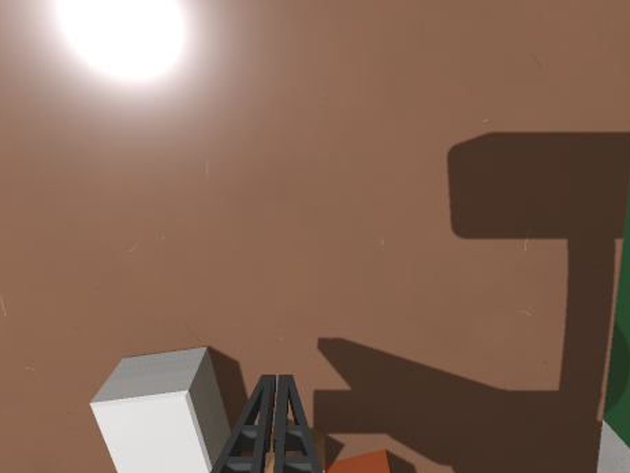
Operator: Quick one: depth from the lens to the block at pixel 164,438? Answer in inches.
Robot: 6.4in
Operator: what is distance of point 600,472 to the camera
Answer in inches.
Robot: 48.5in
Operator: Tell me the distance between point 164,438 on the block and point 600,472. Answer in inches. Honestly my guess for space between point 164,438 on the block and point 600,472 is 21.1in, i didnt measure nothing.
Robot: 59.4in
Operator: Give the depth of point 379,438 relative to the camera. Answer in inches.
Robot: 8in
